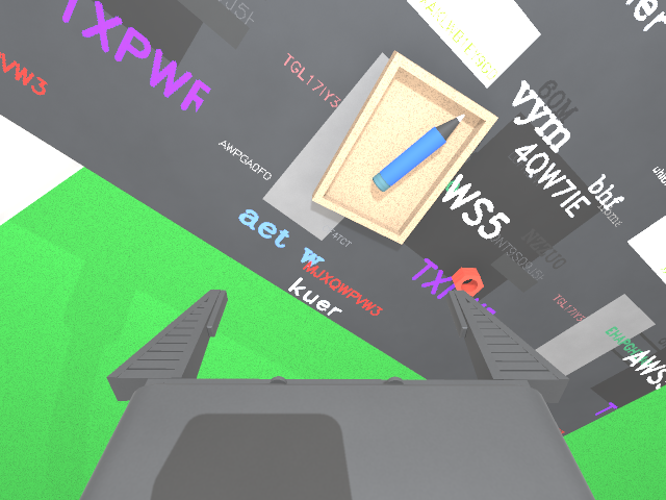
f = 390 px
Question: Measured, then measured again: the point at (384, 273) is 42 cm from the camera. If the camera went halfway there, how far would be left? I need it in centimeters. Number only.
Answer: 21

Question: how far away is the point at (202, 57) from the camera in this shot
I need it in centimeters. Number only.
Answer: 30.6

